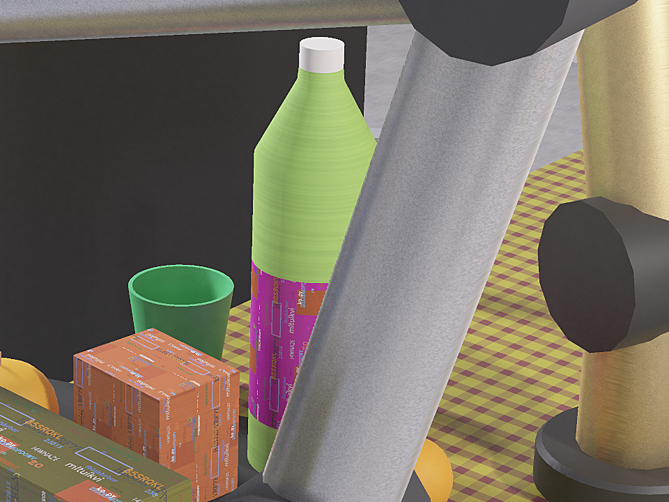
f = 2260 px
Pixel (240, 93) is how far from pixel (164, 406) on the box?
86 cm
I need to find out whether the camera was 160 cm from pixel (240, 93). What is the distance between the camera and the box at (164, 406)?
151 cm
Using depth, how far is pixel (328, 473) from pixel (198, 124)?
119 cm
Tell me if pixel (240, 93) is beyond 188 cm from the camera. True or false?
True
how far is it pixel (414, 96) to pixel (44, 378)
63 cm
